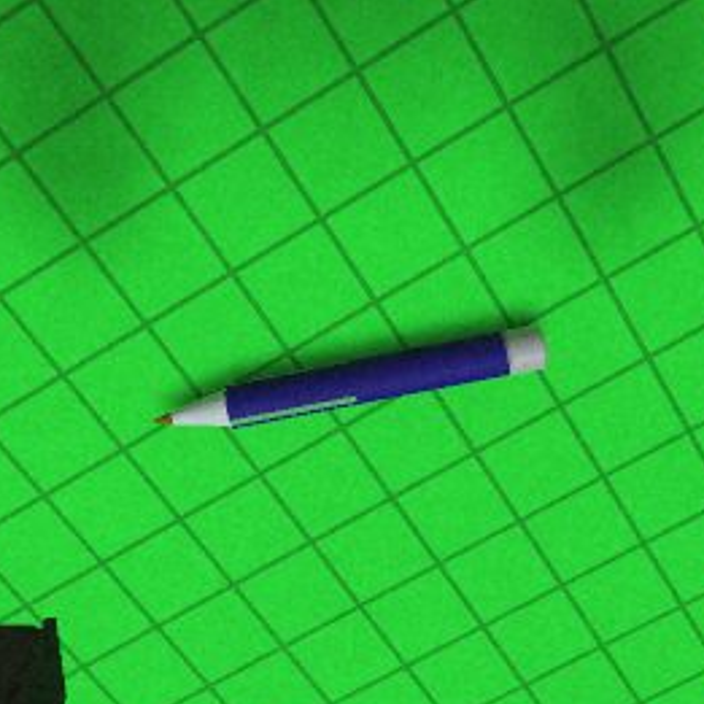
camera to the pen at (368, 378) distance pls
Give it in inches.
7.6 in
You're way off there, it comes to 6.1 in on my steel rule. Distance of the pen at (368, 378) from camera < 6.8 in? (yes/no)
Yes
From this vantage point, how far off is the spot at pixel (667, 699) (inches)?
7.9 in
